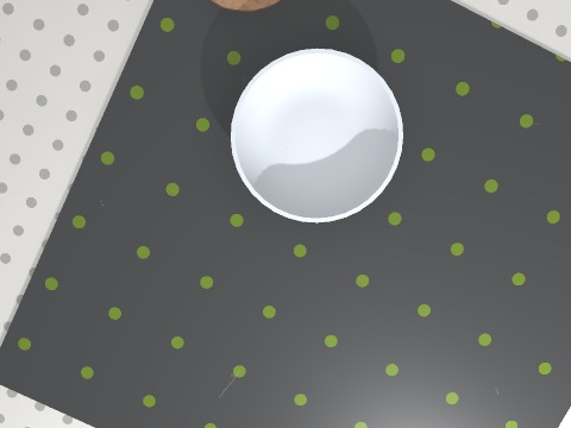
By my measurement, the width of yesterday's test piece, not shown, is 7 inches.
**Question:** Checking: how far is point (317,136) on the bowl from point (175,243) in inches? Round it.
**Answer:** ~5 inches.

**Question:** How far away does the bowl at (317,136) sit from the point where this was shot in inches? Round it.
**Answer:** ~14 inches.

